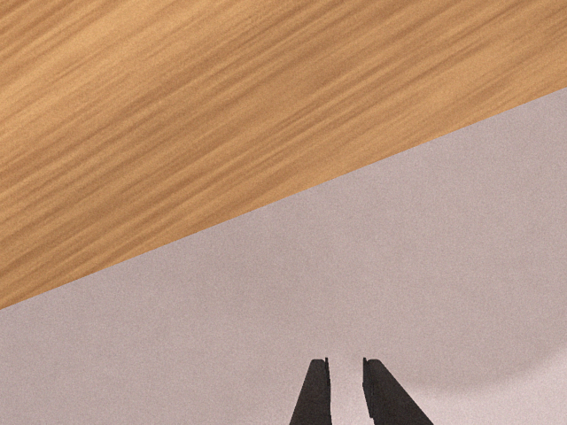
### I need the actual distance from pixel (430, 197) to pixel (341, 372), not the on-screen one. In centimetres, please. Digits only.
5

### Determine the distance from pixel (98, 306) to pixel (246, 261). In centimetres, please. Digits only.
4

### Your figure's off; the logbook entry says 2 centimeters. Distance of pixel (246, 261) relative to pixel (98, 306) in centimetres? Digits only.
2

